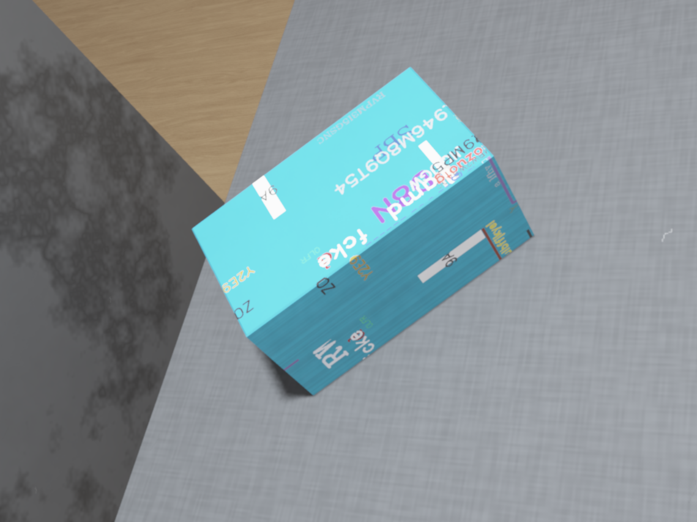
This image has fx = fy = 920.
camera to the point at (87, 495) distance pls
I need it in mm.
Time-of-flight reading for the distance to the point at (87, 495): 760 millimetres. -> 760 millimetres
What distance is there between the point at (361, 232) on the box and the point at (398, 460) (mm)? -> 96 millimetres
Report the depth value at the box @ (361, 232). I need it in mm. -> 371 millimetres
